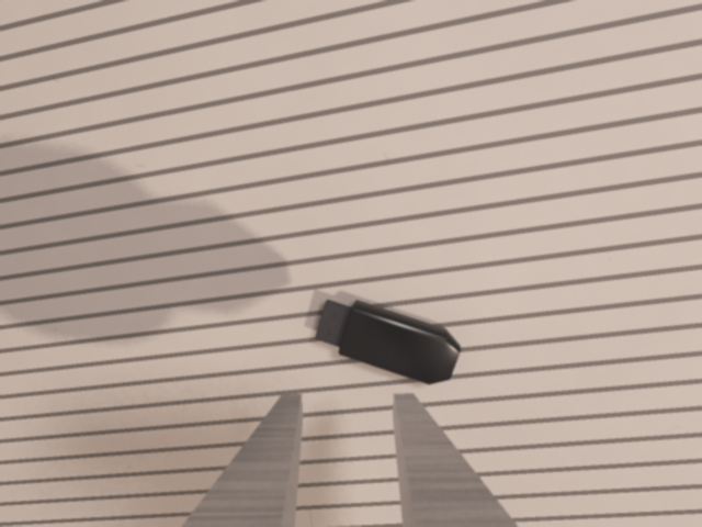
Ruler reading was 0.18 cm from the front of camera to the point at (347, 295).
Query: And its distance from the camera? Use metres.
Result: It looks closer to 0.18m, so I'd double-check that 0.18 cm.
